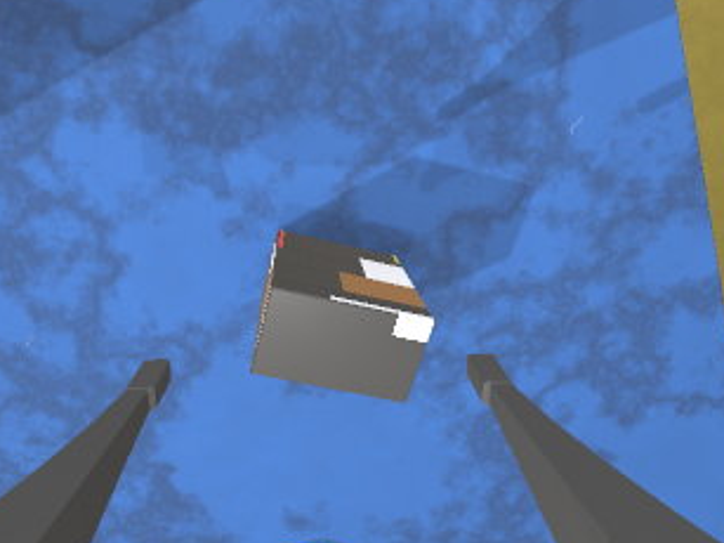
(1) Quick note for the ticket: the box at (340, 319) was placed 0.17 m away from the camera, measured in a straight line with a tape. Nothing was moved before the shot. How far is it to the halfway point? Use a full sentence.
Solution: Going by the figure you gave, it's 0.085 m.
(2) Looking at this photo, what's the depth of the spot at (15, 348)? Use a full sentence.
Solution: The z-distance from the camera to the spot at (15, 348) is 0.229 m.
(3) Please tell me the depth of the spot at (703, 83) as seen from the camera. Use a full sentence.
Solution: The z-distance from the camera to the spot at (703, 83) is 0.783 m.
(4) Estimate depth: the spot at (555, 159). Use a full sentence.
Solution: The z-distance from the camera to the spot at (555, 159) is 0.232 m.
